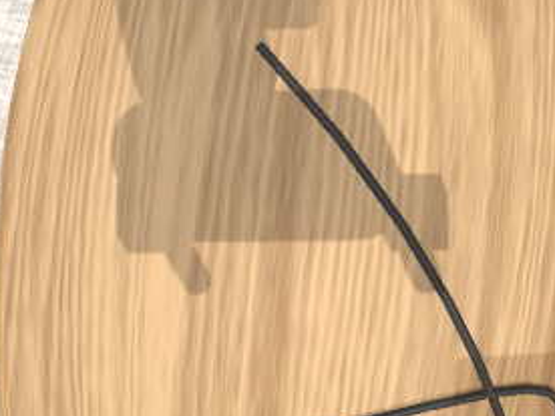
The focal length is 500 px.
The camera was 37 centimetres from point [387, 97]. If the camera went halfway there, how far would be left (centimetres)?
That would be 18.5 centimetres.
